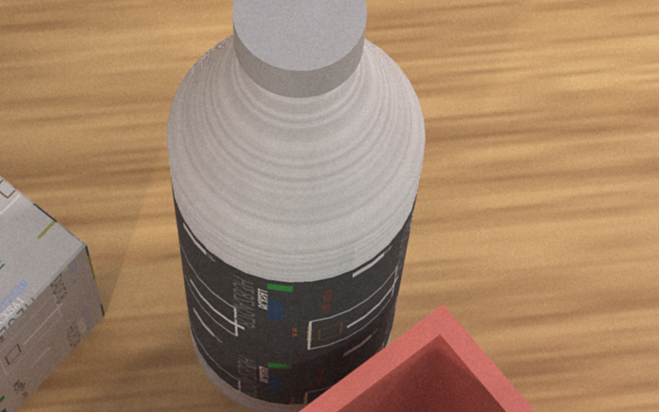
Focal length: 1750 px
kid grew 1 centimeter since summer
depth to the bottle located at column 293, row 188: 42 centimeters.
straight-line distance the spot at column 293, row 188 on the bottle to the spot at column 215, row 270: 5 centimeters.
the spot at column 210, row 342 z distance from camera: 53 centimeters.
